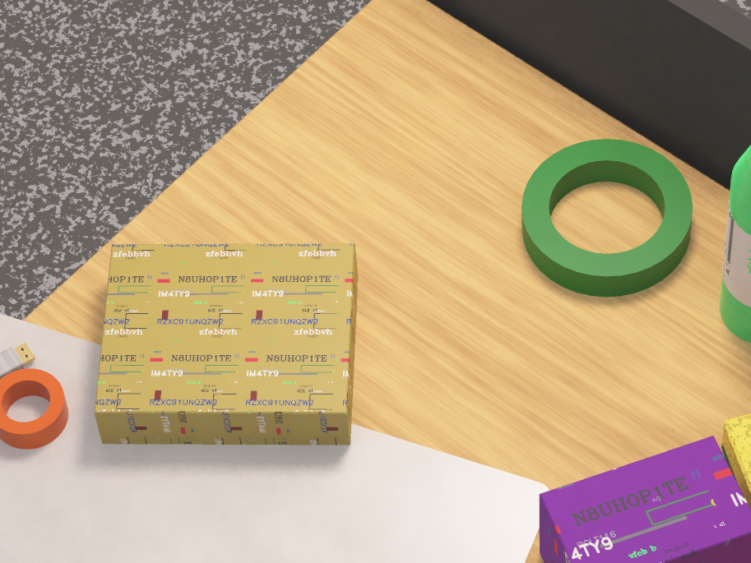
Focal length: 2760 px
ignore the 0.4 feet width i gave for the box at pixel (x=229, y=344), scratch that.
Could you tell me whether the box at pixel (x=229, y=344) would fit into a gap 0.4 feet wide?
no
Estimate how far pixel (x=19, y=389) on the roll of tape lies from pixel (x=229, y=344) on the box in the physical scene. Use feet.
0.5 feet
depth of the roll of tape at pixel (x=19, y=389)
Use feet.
5.9 feet
